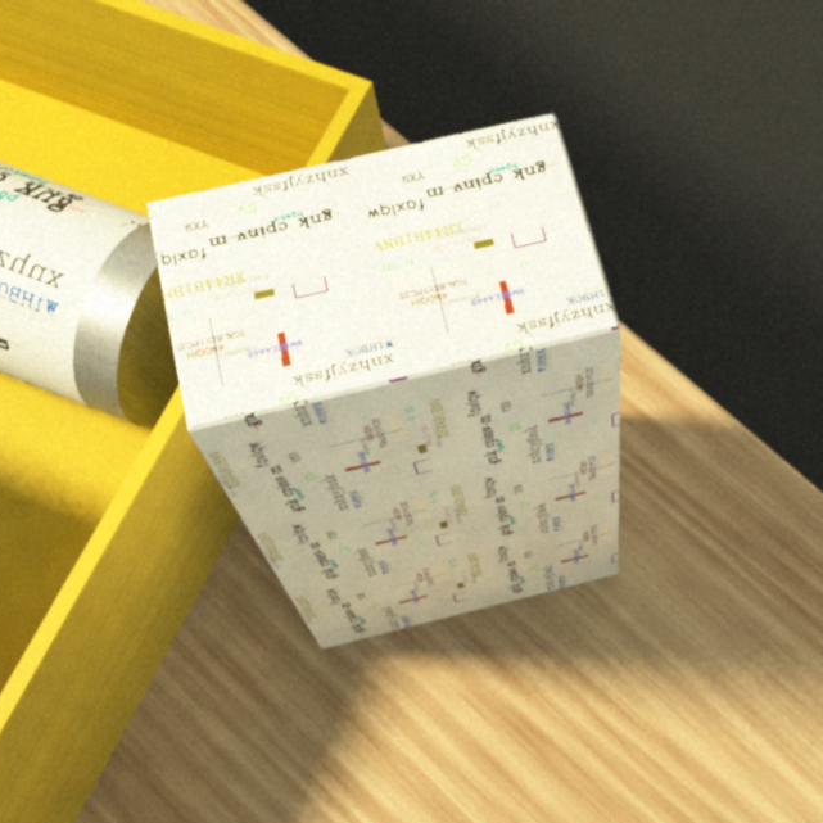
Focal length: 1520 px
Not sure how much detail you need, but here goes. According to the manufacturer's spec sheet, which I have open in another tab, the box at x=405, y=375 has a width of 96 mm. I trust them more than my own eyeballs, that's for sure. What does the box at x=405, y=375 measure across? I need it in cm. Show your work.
True size = 9.6 cm (as stated)
There's nothing to calculate: the width is 9.6 cm.
